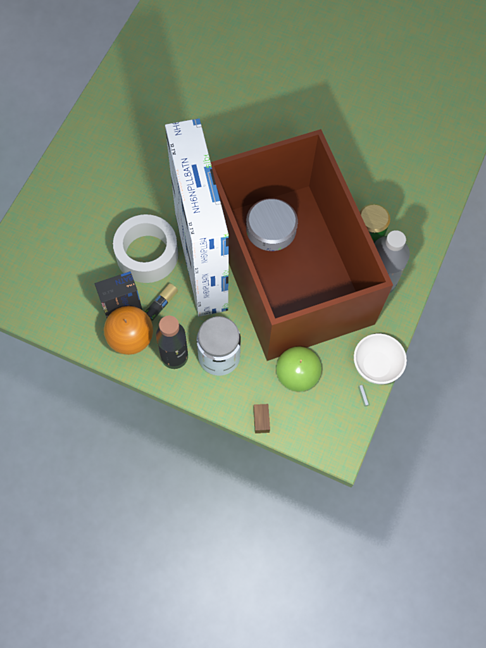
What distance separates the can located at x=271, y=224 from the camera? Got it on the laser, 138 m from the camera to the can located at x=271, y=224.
Roughly 138 cm. The 138 m figure must have the wrong number or unit.

